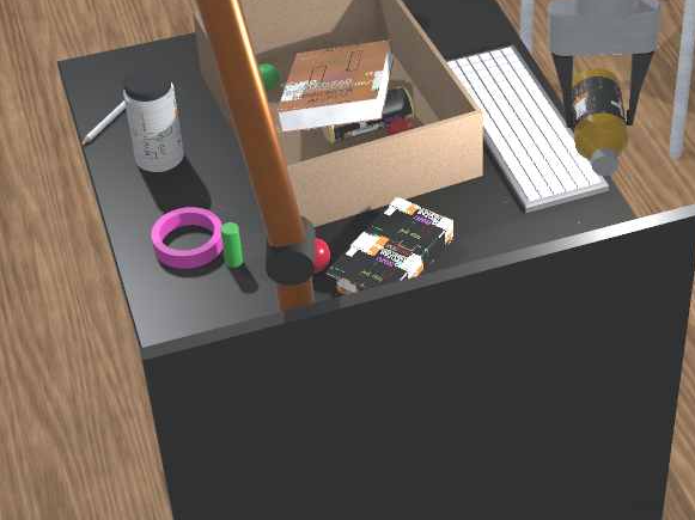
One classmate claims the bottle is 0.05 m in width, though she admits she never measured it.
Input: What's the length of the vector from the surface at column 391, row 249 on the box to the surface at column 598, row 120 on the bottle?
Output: 0.47 m.
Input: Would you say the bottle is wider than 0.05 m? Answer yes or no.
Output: Yes.
